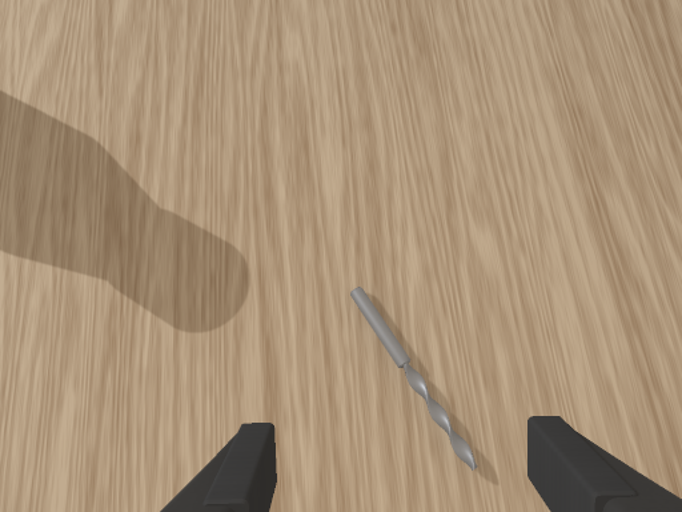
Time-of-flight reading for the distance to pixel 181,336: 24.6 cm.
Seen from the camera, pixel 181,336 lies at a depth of 24.6 cm.
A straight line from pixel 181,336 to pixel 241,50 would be 15.9 cm long.
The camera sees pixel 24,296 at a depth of 26 cm.
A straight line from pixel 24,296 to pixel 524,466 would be 23.7 cm long.
